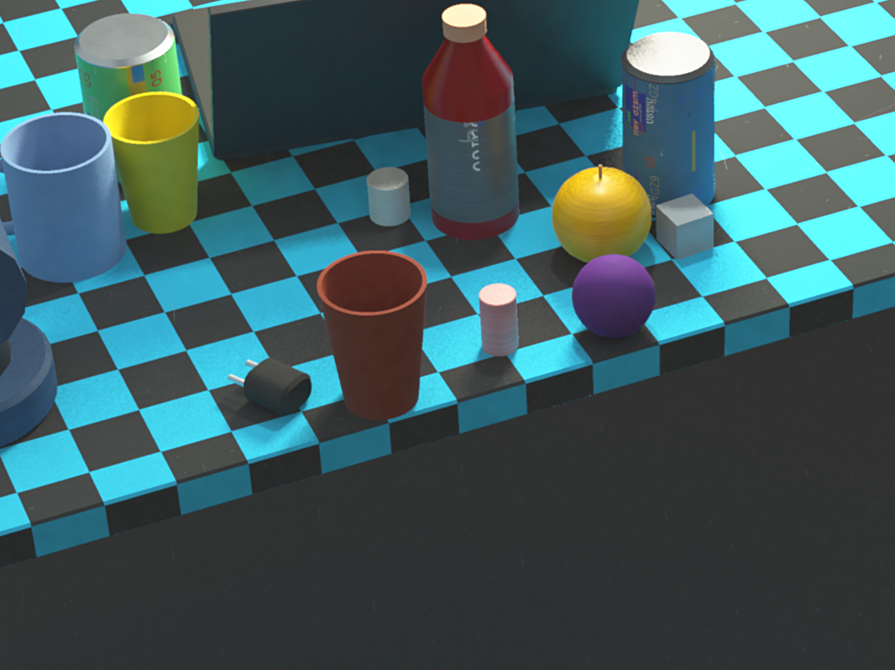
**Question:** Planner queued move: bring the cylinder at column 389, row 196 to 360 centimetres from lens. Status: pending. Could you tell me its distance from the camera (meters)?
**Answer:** About 2.1 meters.

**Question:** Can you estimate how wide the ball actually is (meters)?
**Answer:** About 0.06 meters.

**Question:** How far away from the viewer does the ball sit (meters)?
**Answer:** About 1.95 meters.

